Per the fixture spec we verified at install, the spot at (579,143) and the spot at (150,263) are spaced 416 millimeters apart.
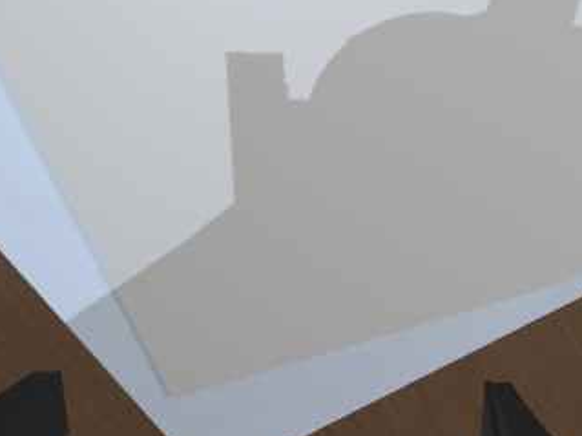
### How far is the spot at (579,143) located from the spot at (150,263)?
416 millimeters

